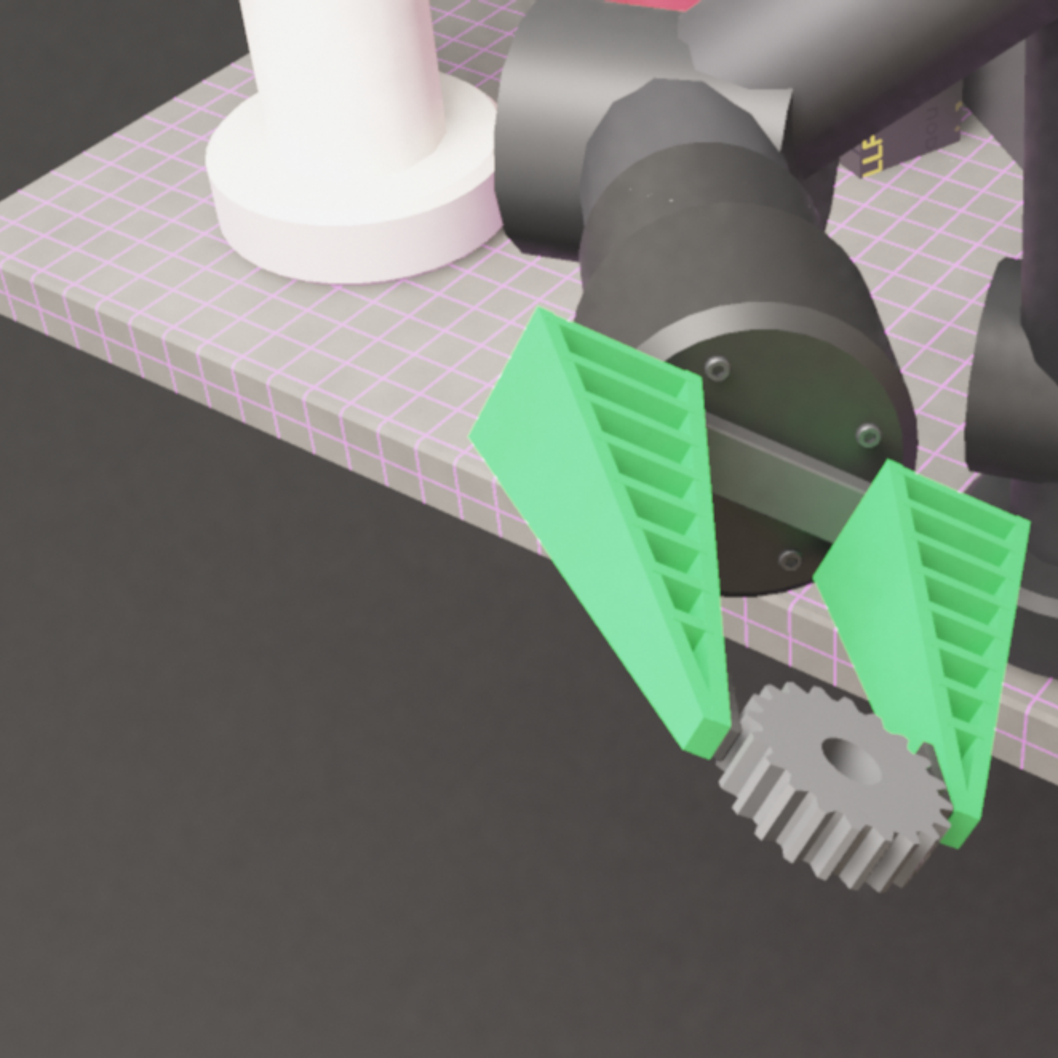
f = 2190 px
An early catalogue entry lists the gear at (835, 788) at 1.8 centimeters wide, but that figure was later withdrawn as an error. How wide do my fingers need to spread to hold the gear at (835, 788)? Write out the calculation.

Depth ≈ 33.8 cm
Endpoints: (741, 727), (930, 853)
Size in pixels = √((930 - 741)² + (853 - 727)²) = 227 px
Actual size = depth · size in pixels / focal length = 33.8 · 227 / 2190 = 3.5 cm
